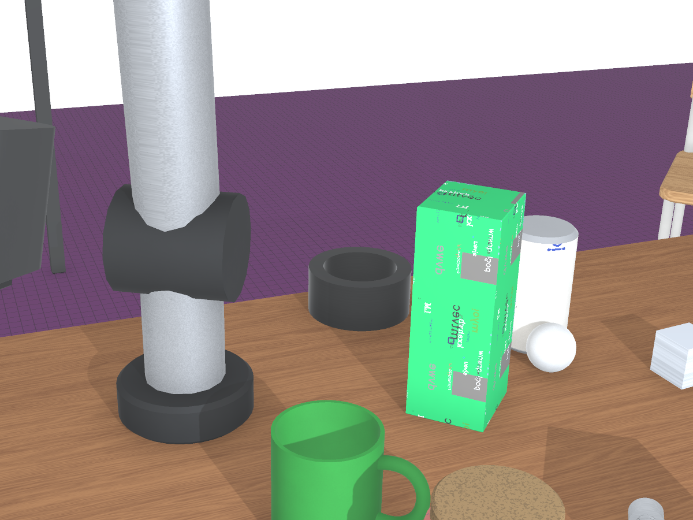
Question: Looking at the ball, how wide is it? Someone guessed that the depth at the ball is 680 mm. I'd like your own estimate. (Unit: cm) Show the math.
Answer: Distance ~ 93.0 cm
Edge pixels: (526, 347), (576, 347)
Apparent size = 576 - 526 = 50 px
Focal length ~ 1010 px
Actual size = distance * apparent size / focal length = 93.0 * 50 / 1010 = 4.6 cm
